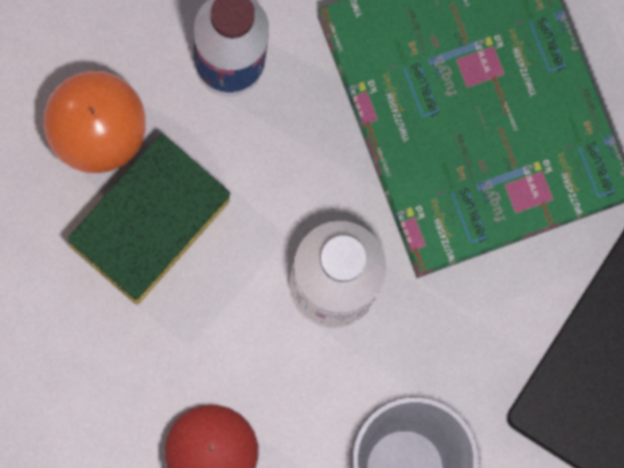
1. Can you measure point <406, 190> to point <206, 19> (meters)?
0.2 meters
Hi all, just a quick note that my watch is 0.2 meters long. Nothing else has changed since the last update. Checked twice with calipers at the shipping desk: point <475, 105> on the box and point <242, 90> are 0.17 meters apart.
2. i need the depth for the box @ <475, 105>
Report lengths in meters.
1.96 meters
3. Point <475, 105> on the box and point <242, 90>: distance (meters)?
0.17 meters
